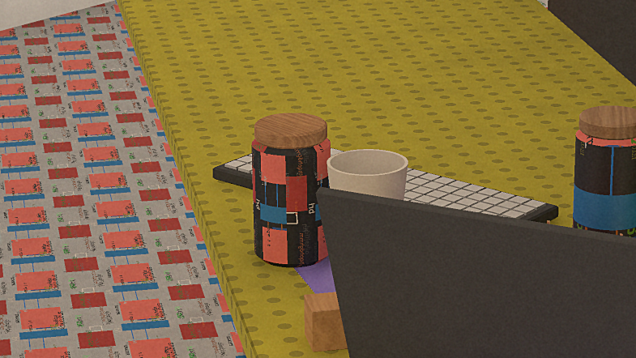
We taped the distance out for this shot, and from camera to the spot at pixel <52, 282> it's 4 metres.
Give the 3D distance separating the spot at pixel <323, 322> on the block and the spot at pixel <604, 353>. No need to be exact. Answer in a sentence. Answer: A string stretched from the spot at pixel <323, 322> on the block to the spot at pixel <604, 353> would measure 0.3 metres.
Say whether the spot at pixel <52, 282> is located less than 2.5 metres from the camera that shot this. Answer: no
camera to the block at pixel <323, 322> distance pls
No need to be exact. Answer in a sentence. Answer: The scene depth at the block at pixel <323, 322> is 1.7 metres.
